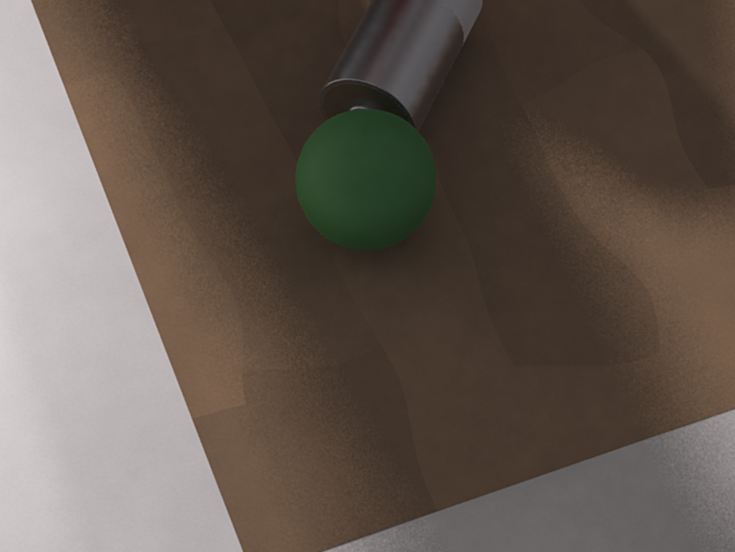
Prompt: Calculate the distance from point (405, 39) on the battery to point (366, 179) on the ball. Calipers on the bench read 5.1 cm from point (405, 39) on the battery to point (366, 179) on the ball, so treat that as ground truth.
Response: 5.1 cm.

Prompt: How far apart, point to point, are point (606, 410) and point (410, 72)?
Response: 10.1 cm.

